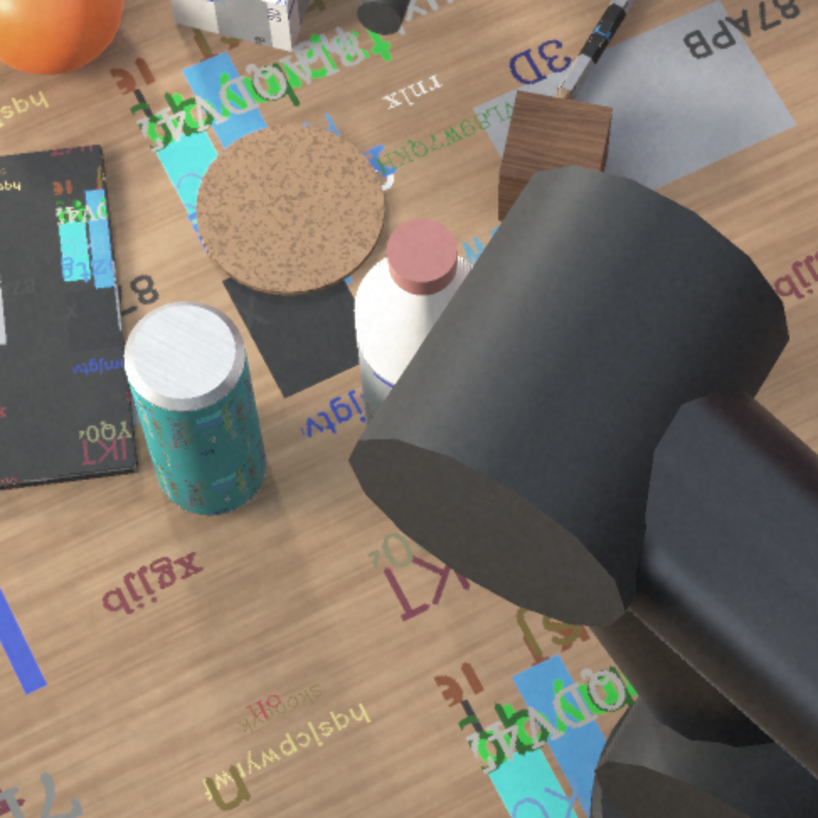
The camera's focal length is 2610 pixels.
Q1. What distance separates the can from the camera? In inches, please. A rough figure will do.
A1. It's roughly 45 inches from the lens.

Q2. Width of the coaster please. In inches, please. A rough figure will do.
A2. I'd put it at 4 inches.

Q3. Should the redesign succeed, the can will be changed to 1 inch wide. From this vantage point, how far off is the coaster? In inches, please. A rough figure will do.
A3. Its depth is about 52 inches.

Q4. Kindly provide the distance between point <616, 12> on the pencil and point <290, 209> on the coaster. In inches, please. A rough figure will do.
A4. Somewhere around 8 inches.

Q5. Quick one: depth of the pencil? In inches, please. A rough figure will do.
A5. Estimated at 54 inches.

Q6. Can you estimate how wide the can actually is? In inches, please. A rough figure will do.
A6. It measures about 2 inches.

